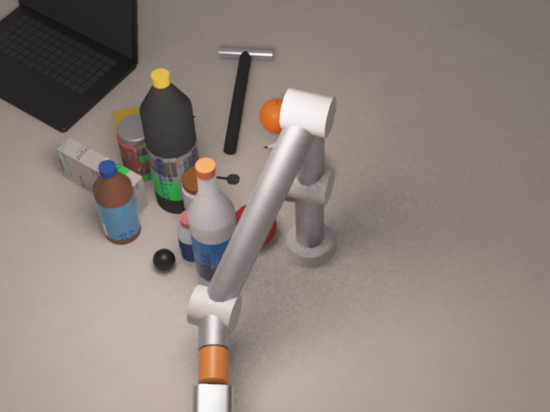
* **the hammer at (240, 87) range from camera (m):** 1.99
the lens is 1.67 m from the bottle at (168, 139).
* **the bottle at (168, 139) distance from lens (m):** 1.67
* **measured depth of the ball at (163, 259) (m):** 1.73
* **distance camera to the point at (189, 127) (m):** 1.68
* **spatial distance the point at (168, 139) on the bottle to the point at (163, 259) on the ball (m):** 0.21
